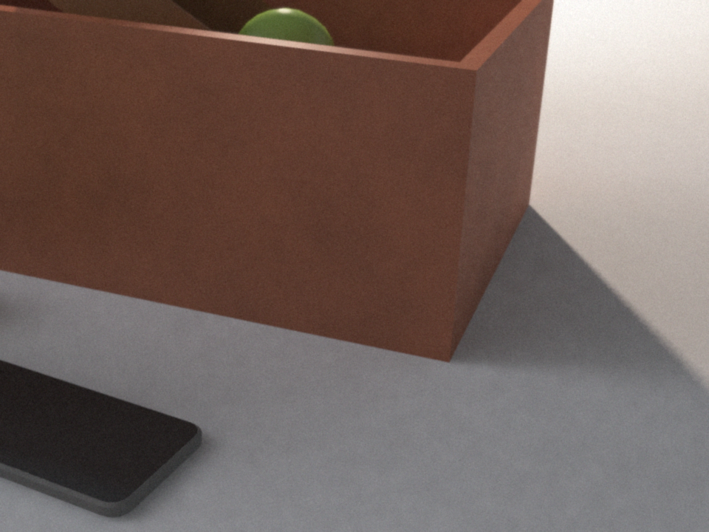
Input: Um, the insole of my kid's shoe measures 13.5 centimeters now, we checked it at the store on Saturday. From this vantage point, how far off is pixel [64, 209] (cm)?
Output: 63.8
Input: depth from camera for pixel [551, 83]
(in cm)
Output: 113.9
